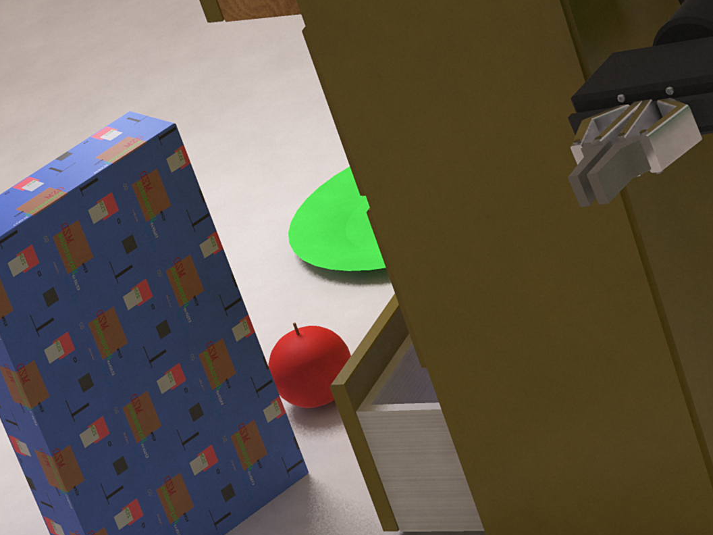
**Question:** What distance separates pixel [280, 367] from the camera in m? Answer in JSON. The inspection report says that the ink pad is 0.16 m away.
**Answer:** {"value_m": 2.47}

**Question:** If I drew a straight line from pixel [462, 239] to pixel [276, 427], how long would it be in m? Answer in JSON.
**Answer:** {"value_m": 0.34}

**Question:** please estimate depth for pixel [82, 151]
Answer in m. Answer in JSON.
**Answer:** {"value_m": 2.29}

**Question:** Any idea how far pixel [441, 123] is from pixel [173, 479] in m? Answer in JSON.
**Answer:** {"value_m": 0.41}

